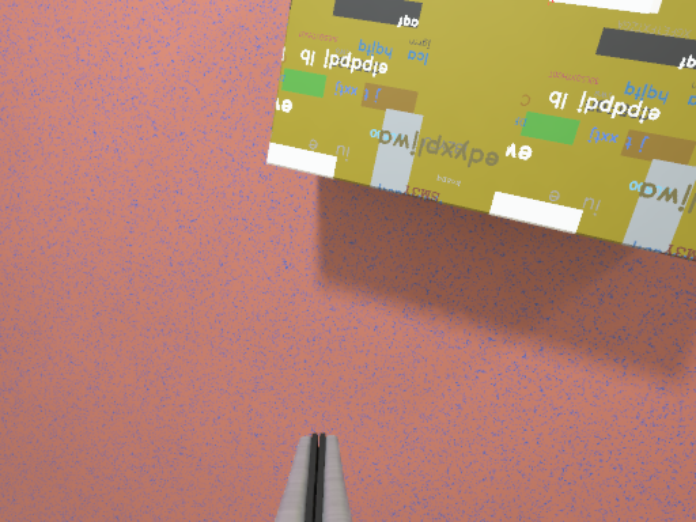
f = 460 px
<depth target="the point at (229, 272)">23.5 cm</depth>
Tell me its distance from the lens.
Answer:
No need to estimate: it's 23.5 cm.
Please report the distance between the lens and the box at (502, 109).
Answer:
Depth: 13.7 cm.
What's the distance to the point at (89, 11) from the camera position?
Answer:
The camera is 22.6 cm from the point at (89, 11).
